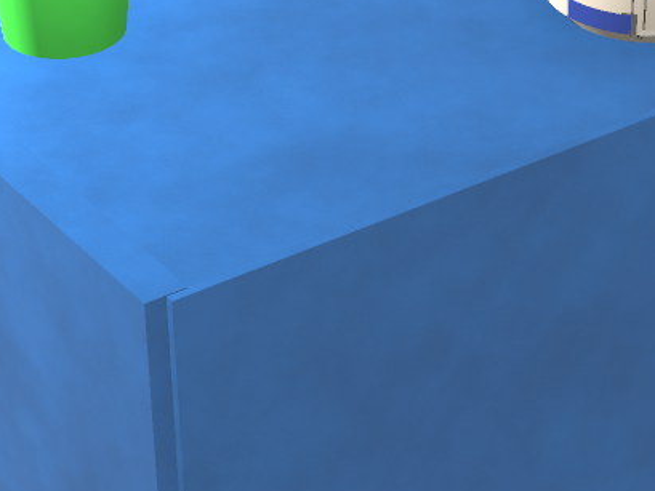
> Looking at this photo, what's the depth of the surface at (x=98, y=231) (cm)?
Approx. 82.9 cm.
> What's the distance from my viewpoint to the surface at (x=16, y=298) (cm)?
Approx. 88.6 cm.
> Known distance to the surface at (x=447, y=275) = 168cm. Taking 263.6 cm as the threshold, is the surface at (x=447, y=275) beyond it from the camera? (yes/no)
No.
